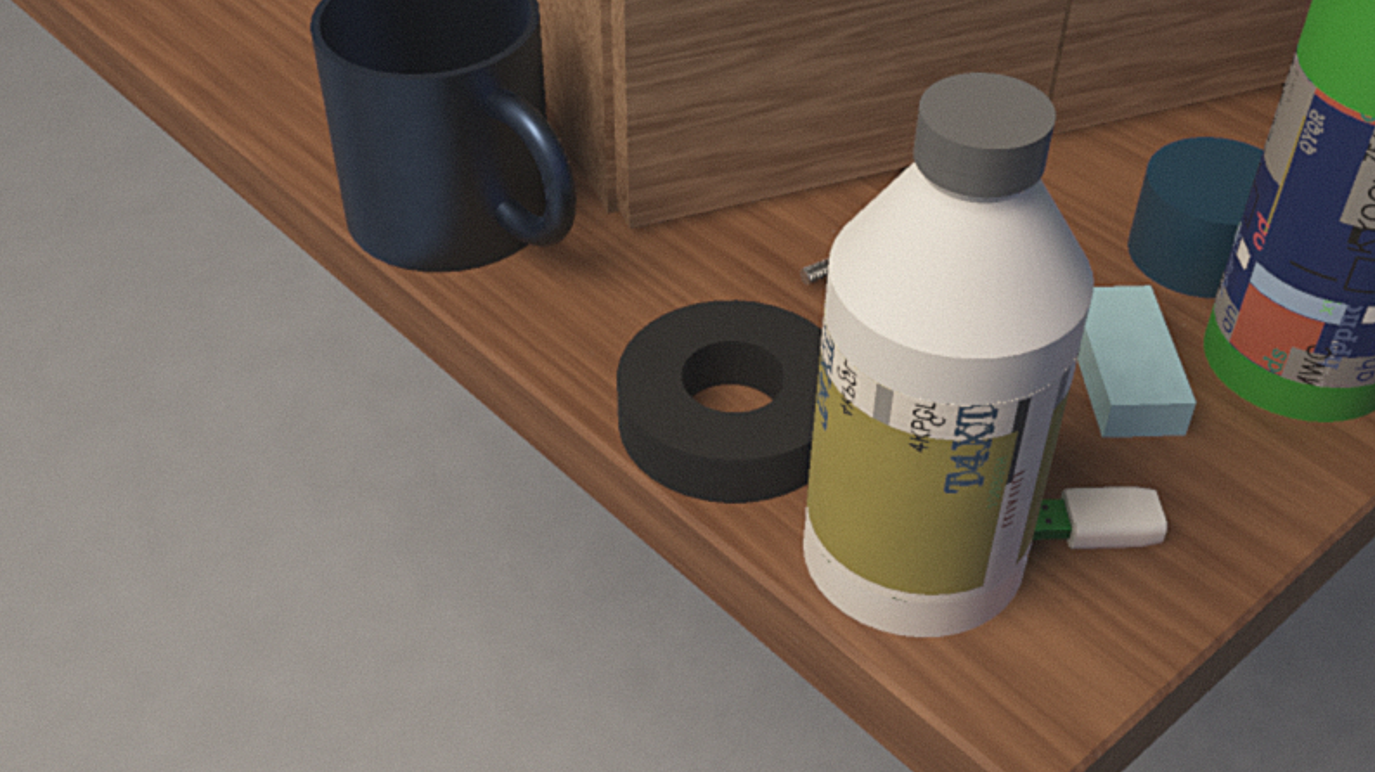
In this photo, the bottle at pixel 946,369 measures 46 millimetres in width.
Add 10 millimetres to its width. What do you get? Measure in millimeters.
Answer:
56 millimetres
